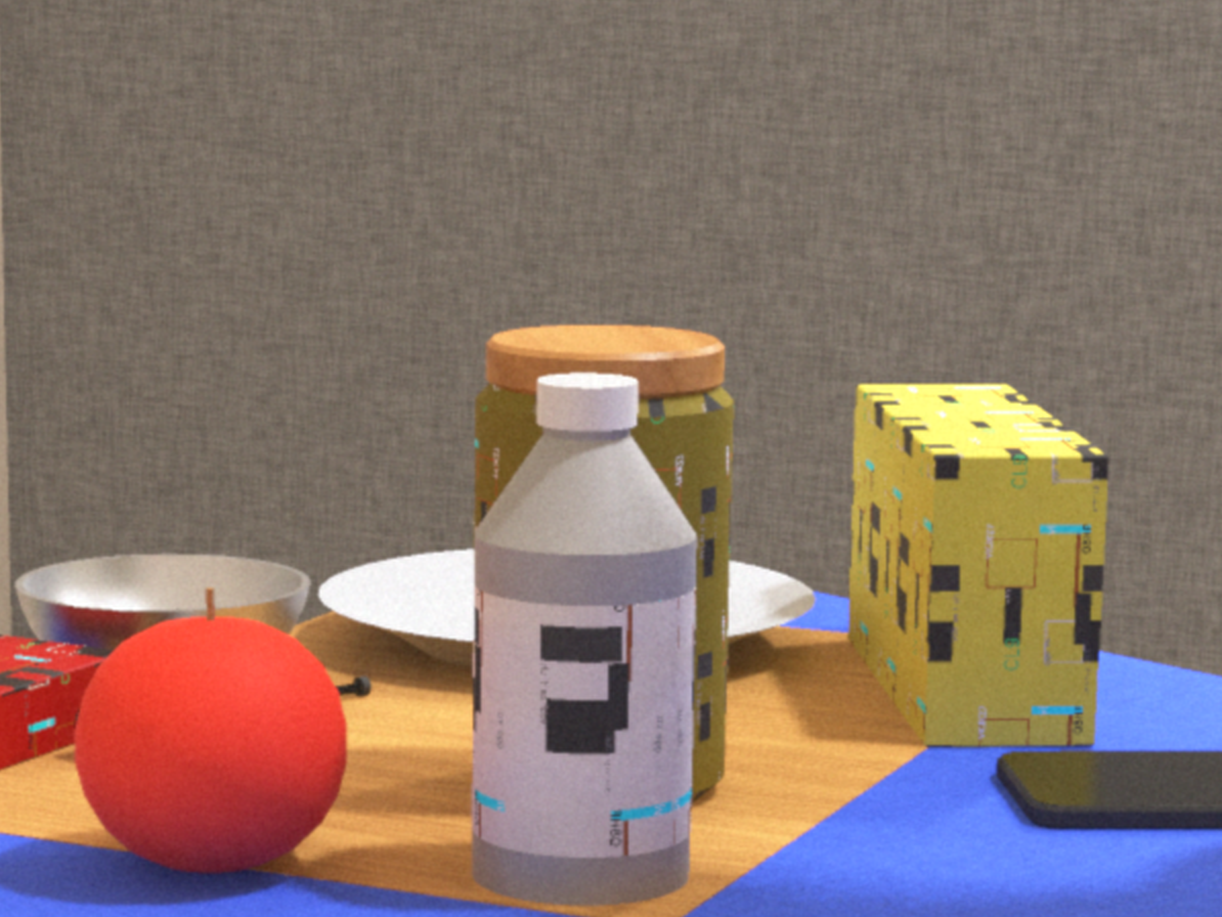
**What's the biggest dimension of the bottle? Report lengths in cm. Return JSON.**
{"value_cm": 16}

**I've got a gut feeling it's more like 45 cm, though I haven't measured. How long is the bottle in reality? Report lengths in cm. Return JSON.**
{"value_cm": 16}

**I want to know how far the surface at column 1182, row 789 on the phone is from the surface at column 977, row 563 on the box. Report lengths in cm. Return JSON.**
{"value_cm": 12}

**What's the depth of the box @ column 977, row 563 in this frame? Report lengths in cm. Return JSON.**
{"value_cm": 121}

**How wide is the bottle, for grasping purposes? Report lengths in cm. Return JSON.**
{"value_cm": 7}

